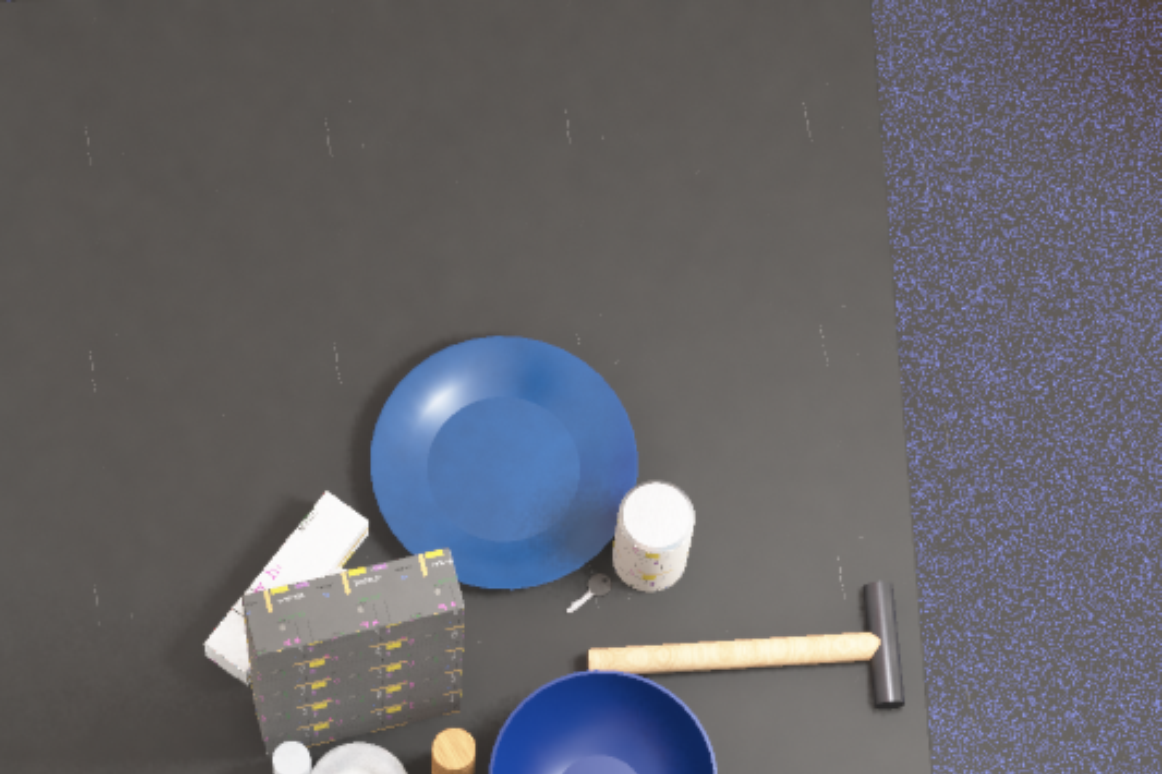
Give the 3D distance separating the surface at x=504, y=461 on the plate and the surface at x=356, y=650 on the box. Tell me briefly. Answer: Roughly 0.38 meters.
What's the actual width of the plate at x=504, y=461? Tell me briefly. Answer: 0.24 meters or so.
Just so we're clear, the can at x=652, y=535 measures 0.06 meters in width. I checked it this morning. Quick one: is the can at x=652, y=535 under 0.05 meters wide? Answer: No
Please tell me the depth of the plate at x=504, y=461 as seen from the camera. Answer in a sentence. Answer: The depth is 3.73 meters.
